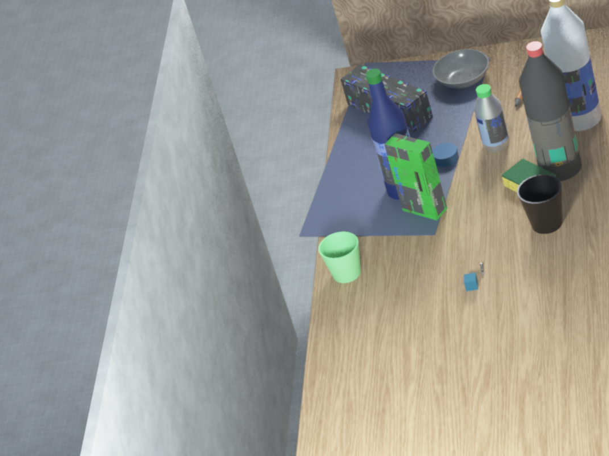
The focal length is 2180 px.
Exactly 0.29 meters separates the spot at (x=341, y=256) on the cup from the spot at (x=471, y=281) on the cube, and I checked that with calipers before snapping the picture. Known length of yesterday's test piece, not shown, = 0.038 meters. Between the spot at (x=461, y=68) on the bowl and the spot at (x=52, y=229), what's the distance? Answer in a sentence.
Taking depth into account, the spot at (x=461, y=68) on the bowl and the spot at (x=52, y=229) are 1.67 meters apart.
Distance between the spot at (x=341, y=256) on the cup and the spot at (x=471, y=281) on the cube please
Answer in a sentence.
As the crow flies, the spot at (x=341, y=256) on the cup to the spot at (x=471, y=281) on the cube is 0.29 meters.
